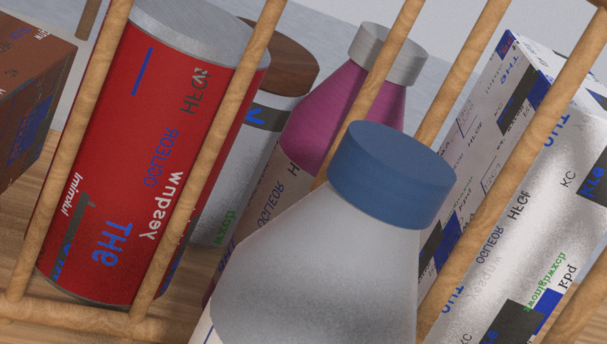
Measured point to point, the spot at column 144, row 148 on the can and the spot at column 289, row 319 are 5.4 in apart.
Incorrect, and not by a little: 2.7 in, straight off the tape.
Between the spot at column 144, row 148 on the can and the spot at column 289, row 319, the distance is 2.7 in.
